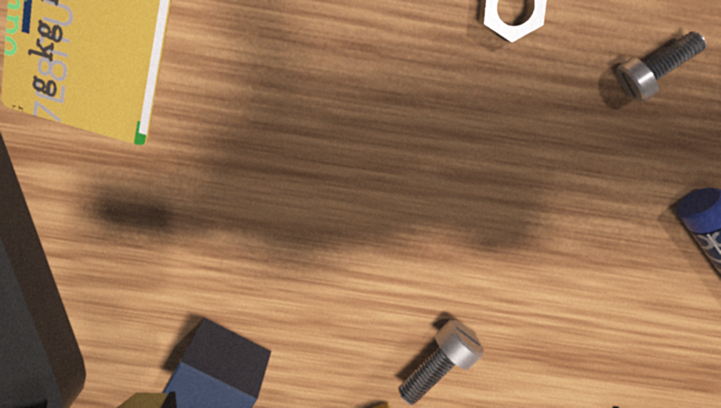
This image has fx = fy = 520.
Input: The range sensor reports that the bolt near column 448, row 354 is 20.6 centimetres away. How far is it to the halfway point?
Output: 10.3 centimetres
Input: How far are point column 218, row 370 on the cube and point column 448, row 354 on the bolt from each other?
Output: 8.9 centimetres
